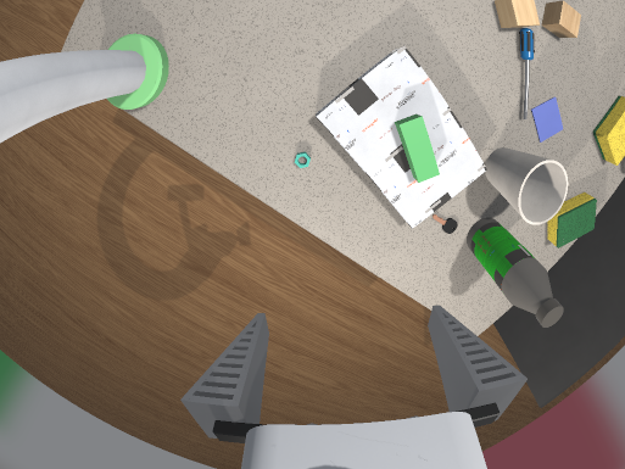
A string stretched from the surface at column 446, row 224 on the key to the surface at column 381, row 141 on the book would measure 15.4 cm.
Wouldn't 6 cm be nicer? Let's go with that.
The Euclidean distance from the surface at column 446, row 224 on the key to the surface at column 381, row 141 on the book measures 15.4 cm.
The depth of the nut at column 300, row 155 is 32.8 cm.
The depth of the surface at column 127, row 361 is 200.5 cm.
